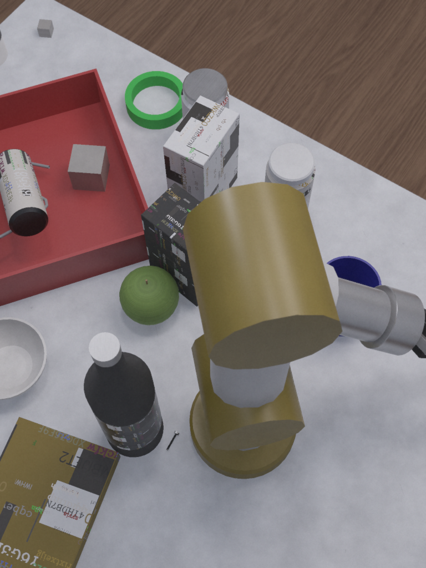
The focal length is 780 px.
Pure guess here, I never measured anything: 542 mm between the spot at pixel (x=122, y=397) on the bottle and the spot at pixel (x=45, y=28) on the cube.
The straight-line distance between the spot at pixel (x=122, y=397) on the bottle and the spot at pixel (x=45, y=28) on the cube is 743 mm.
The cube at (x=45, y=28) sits 1299 mm from the camera.
